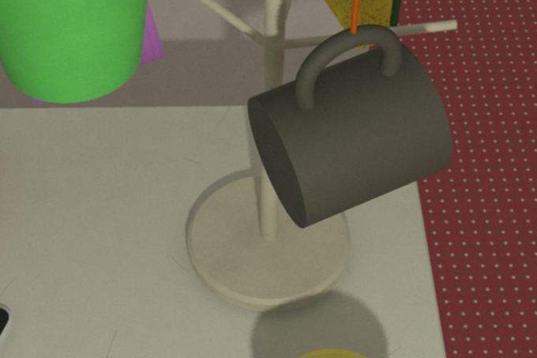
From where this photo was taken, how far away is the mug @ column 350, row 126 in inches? about 21.1 in
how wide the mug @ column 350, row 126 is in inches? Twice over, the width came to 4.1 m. Roughly 4.1 in. The 4.1 m figure must have the wrong number or unit.
